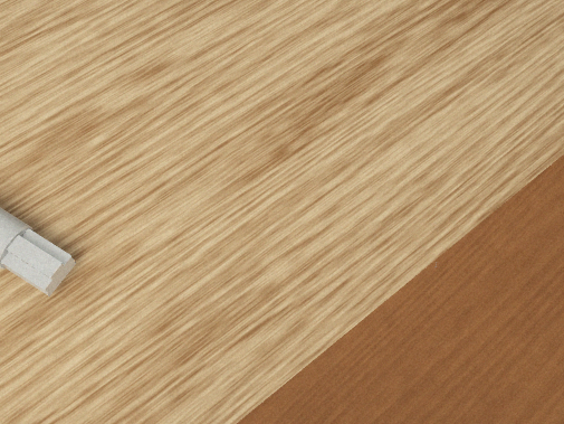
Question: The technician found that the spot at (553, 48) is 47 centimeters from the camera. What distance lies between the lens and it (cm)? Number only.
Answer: 47

